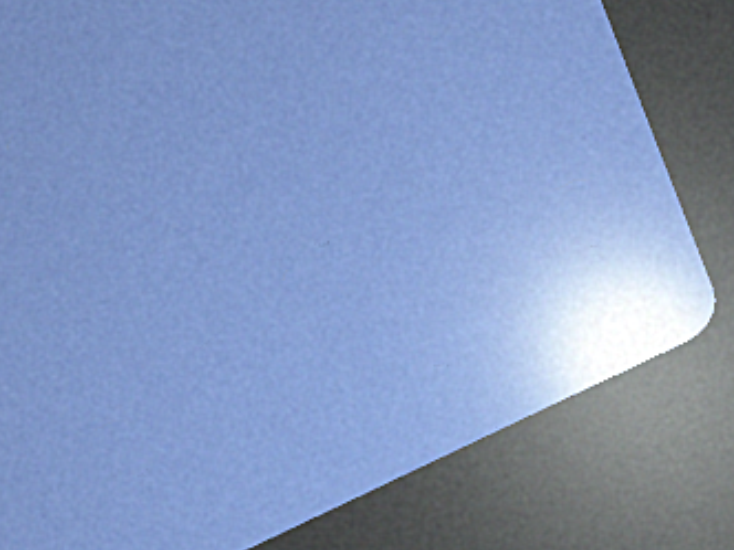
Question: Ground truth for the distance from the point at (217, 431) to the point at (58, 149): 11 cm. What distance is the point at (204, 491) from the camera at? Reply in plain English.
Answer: The point at (204, 491) sits 31.9 cm from the camera.

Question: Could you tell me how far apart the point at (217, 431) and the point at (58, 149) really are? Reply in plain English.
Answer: Measured in 3D, the distance from the point at (217, 431) to the point at (58, 149) is 11 cm.

